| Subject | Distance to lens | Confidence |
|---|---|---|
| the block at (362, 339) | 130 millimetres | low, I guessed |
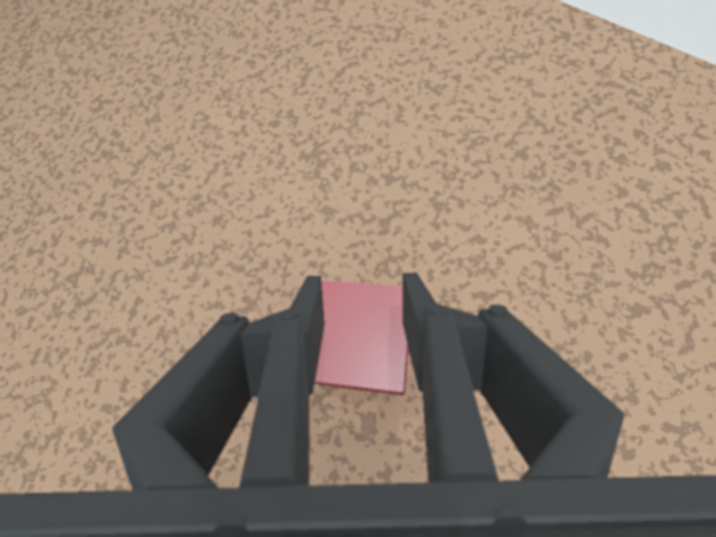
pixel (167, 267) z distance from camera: 233 millimetres.
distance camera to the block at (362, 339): 158 millimetres.
